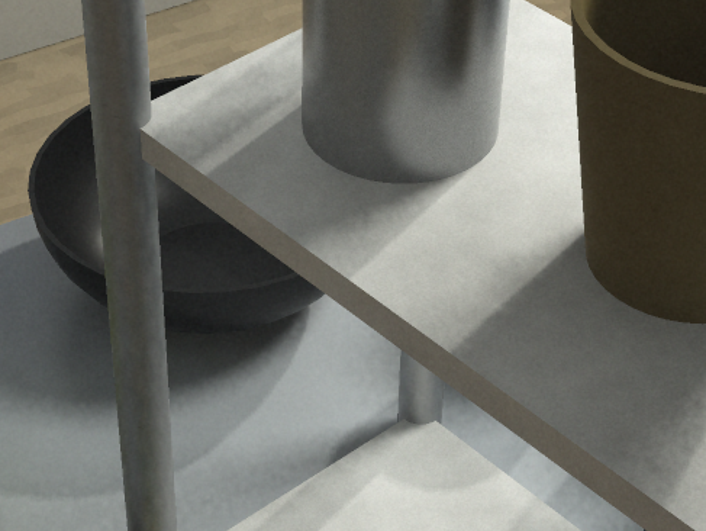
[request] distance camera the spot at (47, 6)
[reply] ~2605 mm
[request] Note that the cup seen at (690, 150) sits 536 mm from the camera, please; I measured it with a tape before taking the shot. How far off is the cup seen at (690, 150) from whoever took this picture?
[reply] 536 mm
